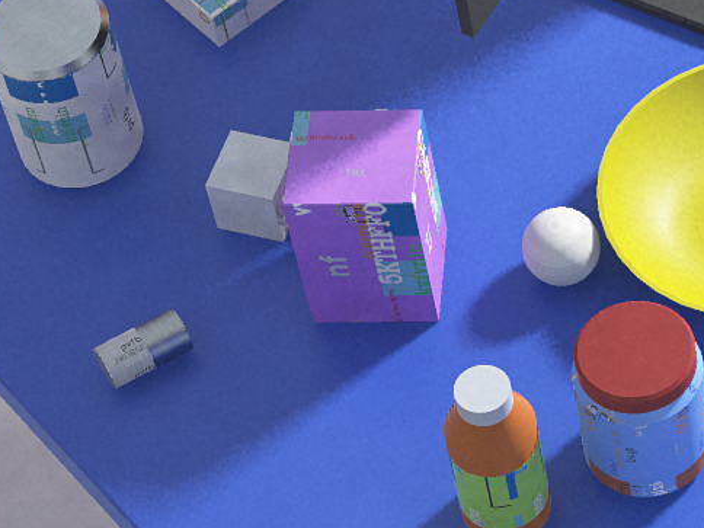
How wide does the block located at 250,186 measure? about 0.04 metres
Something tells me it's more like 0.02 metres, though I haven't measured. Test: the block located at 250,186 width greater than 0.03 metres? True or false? true
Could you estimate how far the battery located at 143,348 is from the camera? about 2.05 metres
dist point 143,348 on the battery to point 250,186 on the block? about 0.11 metres
